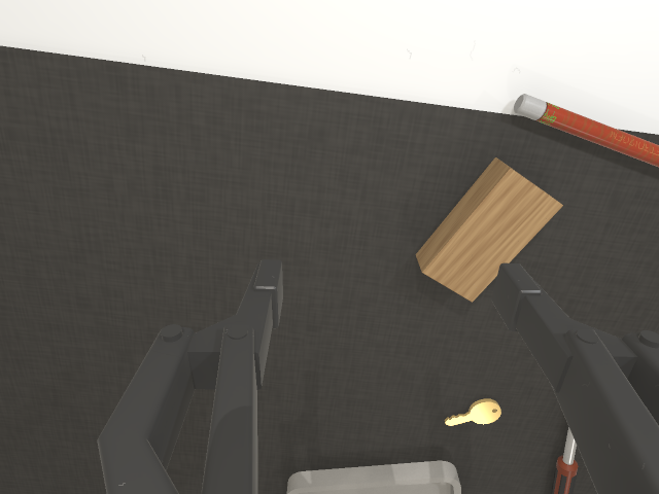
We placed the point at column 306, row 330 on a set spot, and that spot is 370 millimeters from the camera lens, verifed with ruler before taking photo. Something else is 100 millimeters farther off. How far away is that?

It works out to 470 millimeters.

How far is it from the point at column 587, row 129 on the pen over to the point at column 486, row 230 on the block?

It comes to 91 millimeters.

